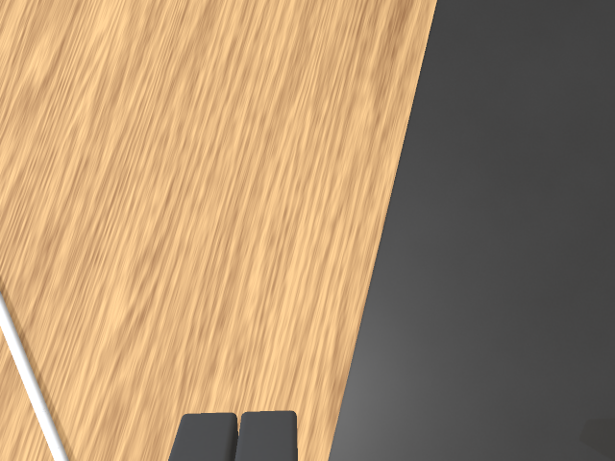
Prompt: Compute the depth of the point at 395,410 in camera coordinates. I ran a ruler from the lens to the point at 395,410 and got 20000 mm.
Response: It looks closer to 197 mm, so I'd double-check that 20000 mm.

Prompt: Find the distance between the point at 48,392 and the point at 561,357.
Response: They're about 183 mm apart.

